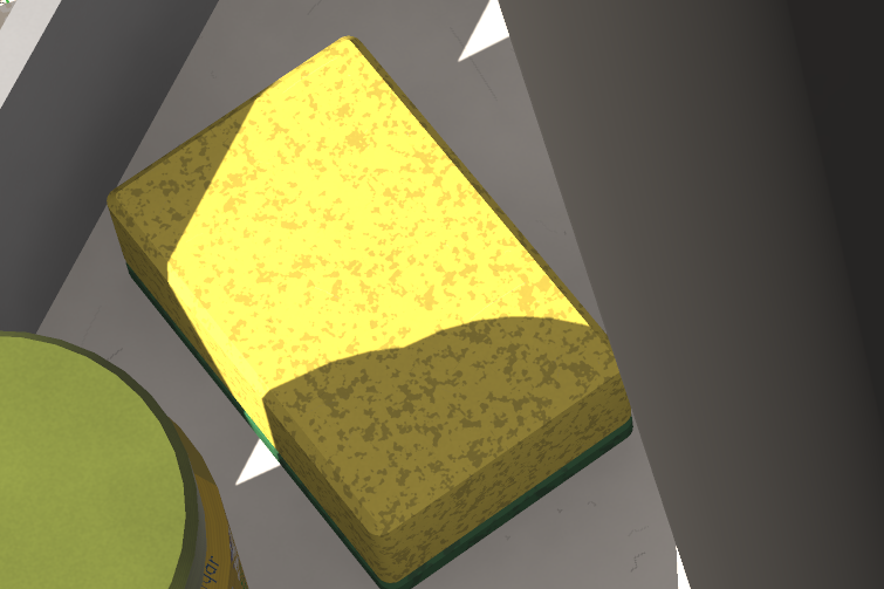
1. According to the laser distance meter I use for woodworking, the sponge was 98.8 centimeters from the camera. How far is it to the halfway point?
49.4 centimeters
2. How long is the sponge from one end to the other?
about 9.7 centimeters
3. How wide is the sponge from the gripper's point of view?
about 6.5 centimeters
